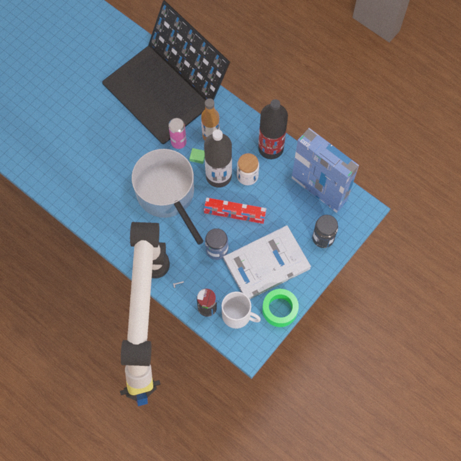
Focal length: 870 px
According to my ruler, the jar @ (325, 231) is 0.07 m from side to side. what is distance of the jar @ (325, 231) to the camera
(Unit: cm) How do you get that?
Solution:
Actual size ~ 7.0 cm, as given
Endpoints: (314, 227), (335, 234)
Size in pixels = sqrt((335 - 314)**2 + (234 - 227)**2) = 22 px
Depth = focal length * actual size / size in pixels = 870 * 7.0 / 22 = 276.8 cm
